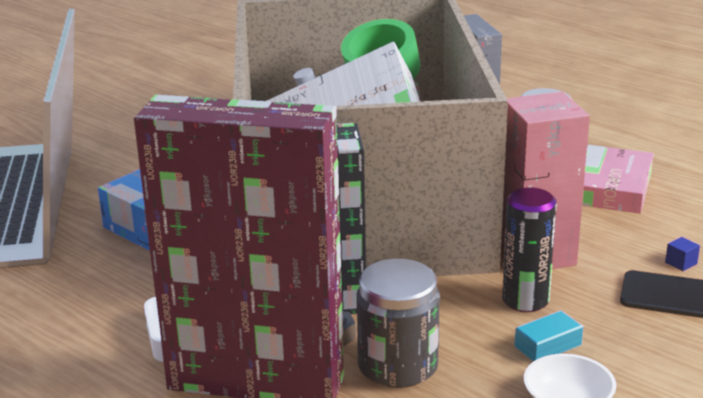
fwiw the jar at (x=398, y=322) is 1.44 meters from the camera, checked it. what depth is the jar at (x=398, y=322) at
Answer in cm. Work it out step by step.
Distance from the camera ≈ 144.0 cm (from the question)
No estimate is needed, so the answer is 144.0 cm.
